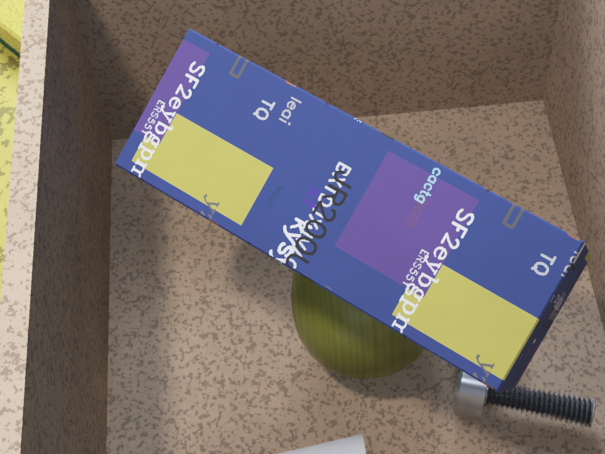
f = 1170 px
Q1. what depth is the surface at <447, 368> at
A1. Roughly 63.8 centimetres.

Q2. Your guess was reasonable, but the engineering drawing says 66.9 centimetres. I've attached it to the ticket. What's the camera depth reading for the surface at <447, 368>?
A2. 66.9 centimetres.

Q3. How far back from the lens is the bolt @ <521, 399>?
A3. Roughly 63.2 centimetres.

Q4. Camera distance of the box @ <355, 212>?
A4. Roughly 52.8 centimetres.

